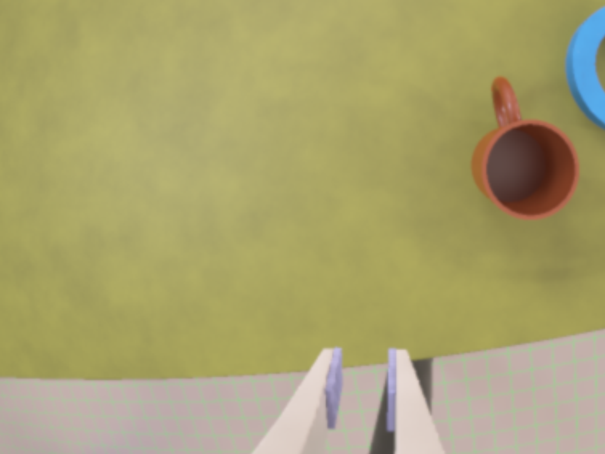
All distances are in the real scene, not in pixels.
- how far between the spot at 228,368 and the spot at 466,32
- 38.7 centimetres
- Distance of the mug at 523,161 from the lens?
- 39.3 centimetres
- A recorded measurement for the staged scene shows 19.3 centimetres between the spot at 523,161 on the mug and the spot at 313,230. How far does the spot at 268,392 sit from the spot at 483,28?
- 122 centimetres
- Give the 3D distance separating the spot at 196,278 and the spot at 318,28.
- 26.1 centimetres
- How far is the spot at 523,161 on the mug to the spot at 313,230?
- 19.3 centimetres
